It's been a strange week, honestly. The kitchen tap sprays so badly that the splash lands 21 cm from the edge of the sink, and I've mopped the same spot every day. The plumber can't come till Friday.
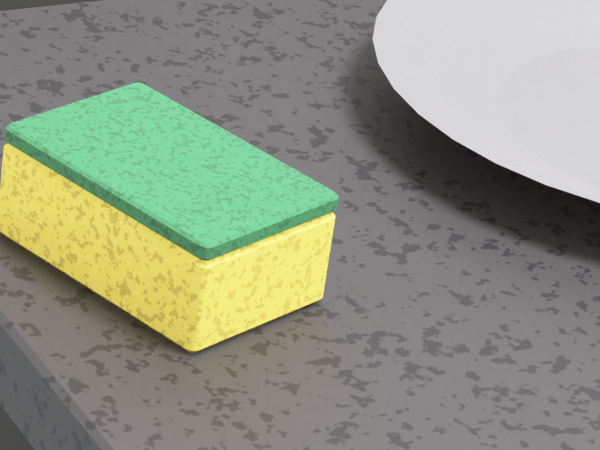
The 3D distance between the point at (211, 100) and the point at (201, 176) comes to 13.9 cm.
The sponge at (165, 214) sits 89.2 cm from the camera.
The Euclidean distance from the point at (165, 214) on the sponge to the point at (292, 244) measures 4.3 cm.
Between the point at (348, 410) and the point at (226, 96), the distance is 20.5 cm.
